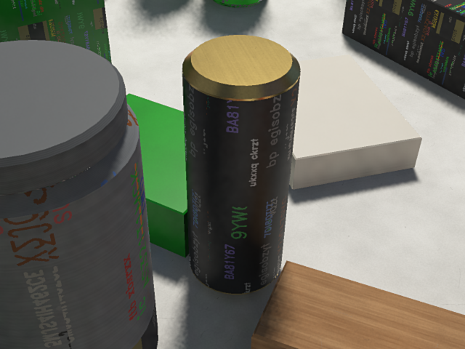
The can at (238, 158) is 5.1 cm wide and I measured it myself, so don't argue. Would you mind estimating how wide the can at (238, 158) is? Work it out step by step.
Actual span ≈ 5.1 cm, as given
So the width is 5.1 cm.
